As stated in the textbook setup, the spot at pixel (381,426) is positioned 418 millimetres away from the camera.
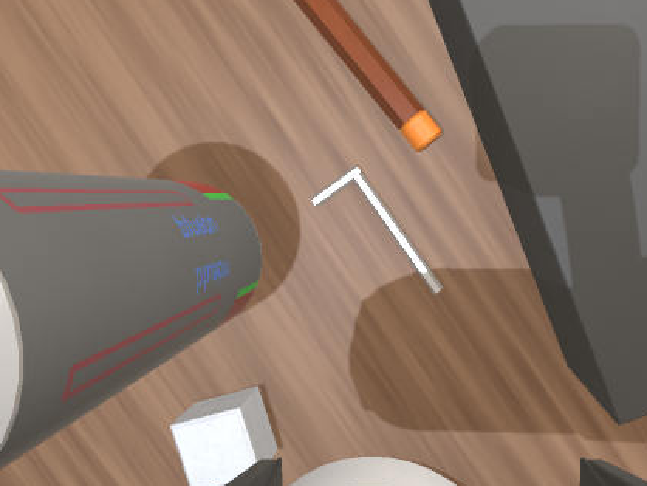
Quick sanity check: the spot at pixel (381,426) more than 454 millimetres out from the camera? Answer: no
